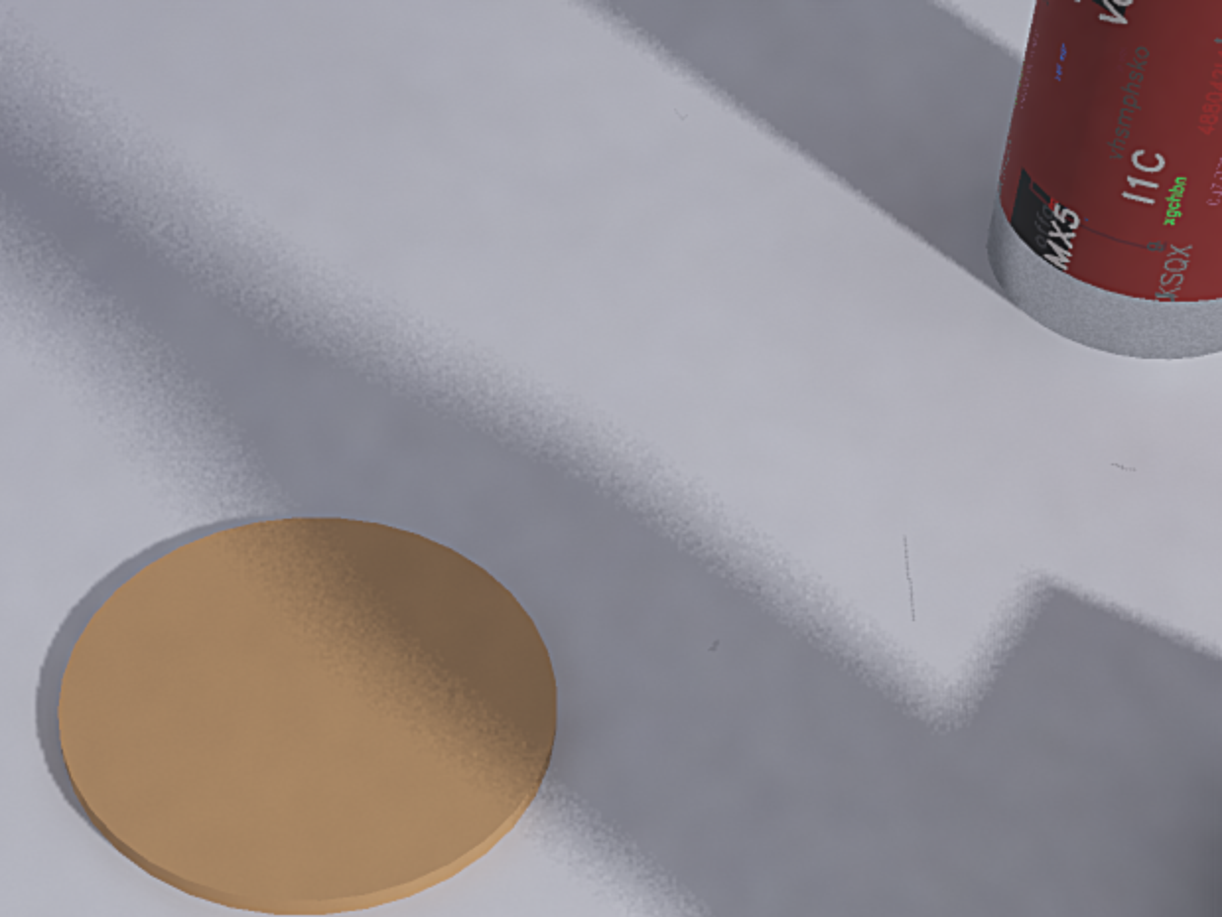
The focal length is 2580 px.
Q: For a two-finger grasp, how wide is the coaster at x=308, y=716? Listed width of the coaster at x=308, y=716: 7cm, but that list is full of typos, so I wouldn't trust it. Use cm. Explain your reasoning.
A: Distance from the camera ≈ 44.1 cm
Endpoints: (60, 715), (556, 715)
Span in pixels = 556 - 60 = 496 px
Actual span = distance from the camera * span in pixels / focal length = 44.1 * 496 / 2580 = 8.5 cm
